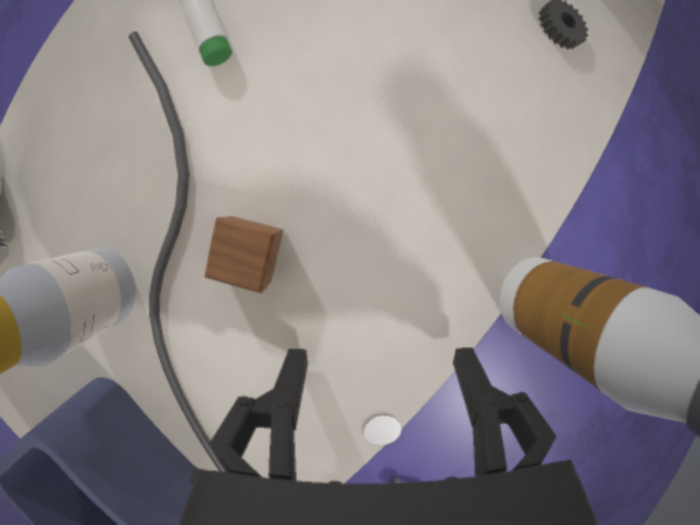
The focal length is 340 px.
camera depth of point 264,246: 131 millimetres
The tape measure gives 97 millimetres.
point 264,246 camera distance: 97 millimetres
